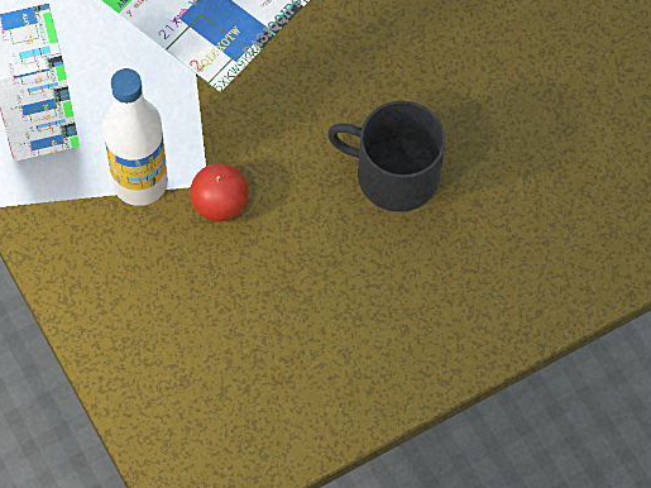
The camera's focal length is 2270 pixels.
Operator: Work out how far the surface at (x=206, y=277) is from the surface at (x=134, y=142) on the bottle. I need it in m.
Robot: 0.19 m
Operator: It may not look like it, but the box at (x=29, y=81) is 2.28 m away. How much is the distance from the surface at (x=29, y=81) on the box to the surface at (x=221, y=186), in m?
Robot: 0.23 m
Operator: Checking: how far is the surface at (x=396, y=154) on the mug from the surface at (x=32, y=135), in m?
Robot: 0.39 m
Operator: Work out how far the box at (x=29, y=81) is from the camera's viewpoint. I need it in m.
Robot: 2.28 m
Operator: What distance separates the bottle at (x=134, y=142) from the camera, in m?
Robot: 2.28 m
